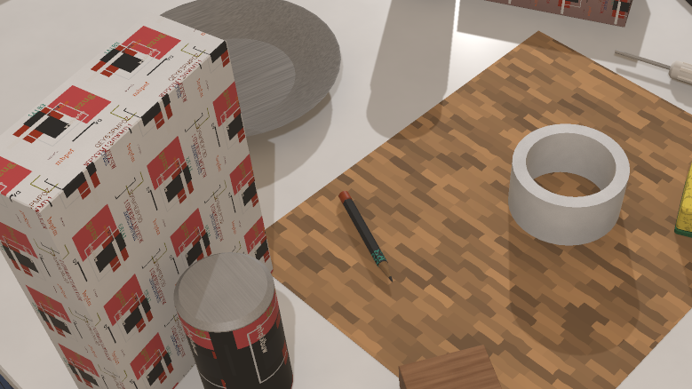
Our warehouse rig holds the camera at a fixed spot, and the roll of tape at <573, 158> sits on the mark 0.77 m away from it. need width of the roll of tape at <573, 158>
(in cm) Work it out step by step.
Distance from the camera ≈ 77.0 cm, as given
Edges: (511, 173), (623, 195)
Size in pixels = √((623 - 511)² + (195 - 173)²) = 114 px
Focal length ≈ 930 px
Physical size = distance from the camera × size in pixels / focal length = 77.0 × 114 / 930 = 9.4 cm
